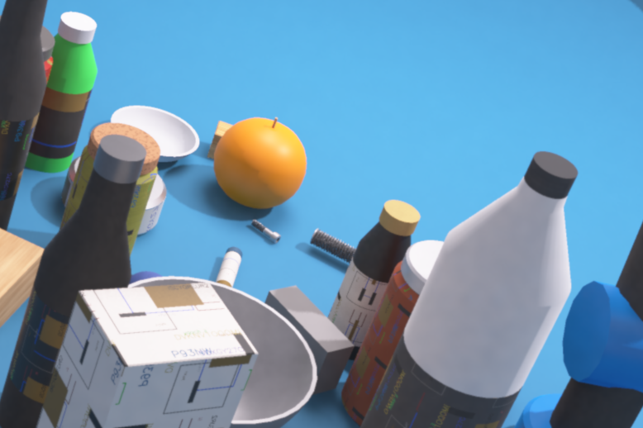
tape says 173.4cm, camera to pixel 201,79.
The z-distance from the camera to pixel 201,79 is 173.4cm.
